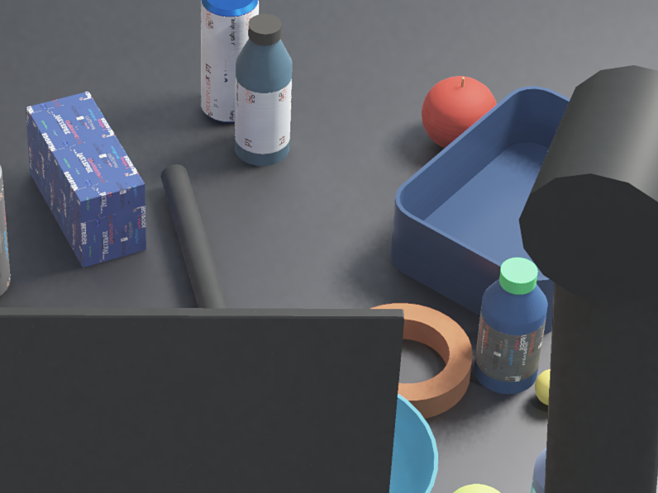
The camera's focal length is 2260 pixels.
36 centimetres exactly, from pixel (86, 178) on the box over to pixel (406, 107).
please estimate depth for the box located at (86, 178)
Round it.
194 centimetres.

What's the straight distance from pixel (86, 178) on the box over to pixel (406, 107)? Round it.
36 centimetres.

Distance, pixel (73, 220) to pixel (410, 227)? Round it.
29 centimetres.

